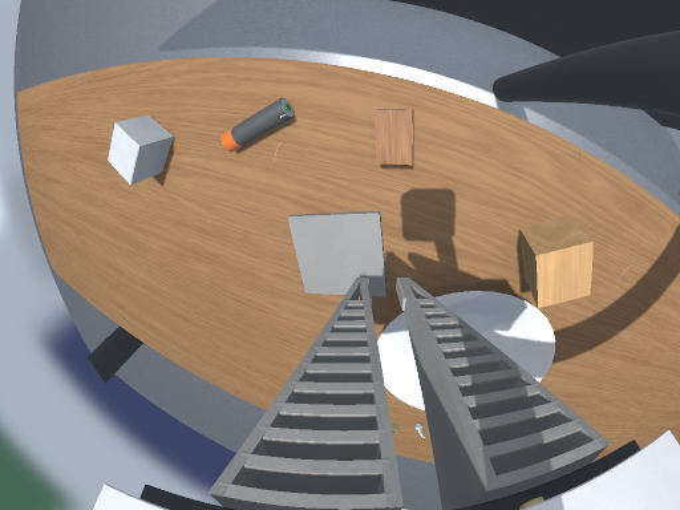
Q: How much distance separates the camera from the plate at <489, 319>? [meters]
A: 0.246
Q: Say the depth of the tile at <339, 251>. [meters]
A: 0.256
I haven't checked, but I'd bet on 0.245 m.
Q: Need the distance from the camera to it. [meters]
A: 0.256
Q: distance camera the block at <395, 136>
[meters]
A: 0.182
